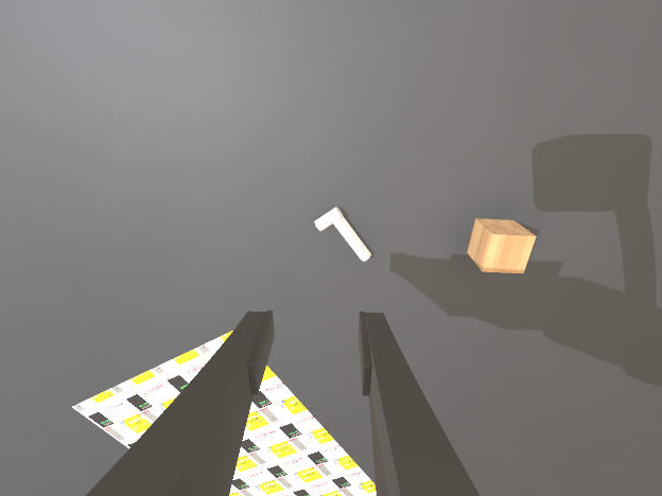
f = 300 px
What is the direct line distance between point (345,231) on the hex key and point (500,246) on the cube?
around 10.3 cm
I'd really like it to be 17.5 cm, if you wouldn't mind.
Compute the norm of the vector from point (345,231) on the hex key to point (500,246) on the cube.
around 10.3 cm
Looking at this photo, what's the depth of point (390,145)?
around 19 cm
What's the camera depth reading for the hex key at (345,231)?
around 21.1 cm
